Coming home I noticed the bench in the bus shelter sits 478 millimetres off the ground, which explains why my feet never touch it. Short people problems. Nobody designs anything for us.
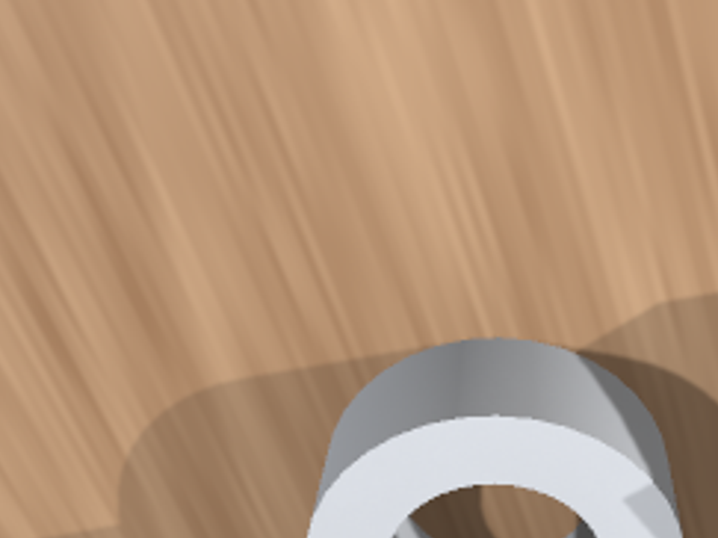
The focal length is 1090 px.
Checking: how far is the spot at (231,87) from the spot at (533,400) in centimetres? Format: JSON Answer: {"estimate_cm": 6}
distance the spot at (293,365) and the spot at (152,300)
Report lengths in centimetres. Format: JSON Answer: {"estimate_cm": 2.3}
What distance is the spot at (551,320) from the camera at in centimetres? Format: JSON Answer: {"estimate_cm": 16.2}
